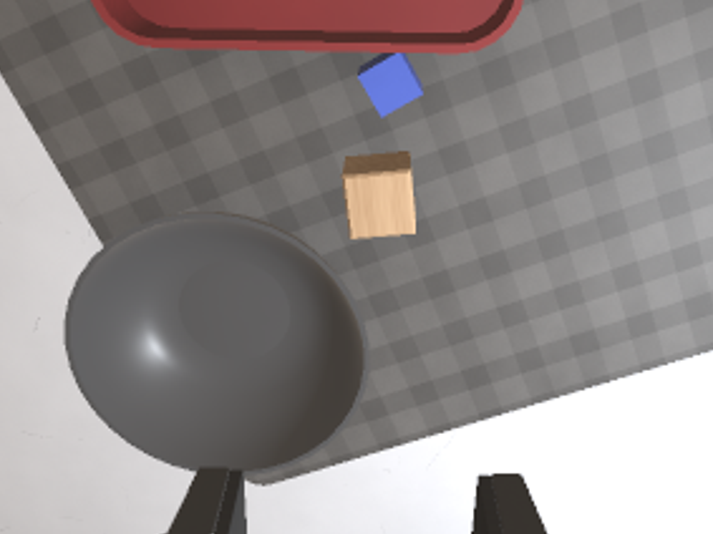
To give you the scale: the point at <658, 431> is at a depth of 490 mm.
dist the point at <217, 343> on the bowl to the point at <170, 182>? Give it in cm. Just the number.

10.1

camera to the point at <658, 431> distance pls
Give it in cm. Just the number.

49

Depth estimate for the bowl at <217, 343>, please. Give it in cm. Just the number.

47.1

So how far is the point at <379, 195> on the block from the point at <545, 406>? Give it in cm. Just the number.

18.6

